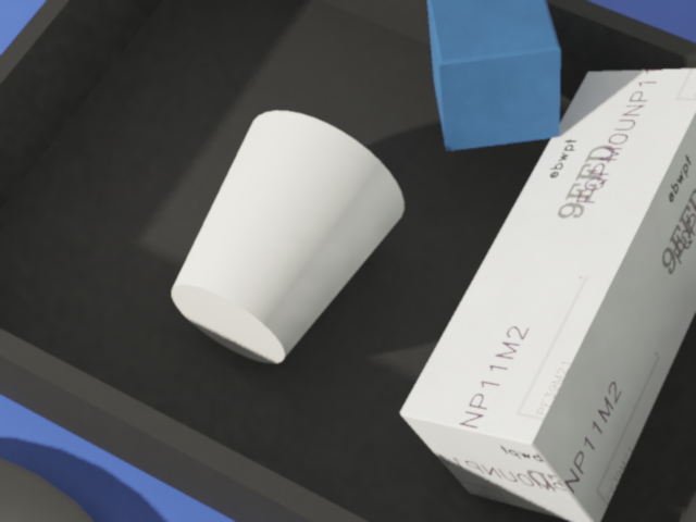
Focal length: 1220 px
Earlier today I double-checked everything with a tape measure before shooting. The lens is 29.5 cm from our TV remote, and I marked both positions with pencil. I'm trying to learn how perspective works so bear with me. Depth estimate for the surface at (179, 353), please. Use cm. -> 60.9 centimeters
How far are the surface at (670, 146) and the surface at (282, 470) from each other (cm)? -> 23.4 centimeters
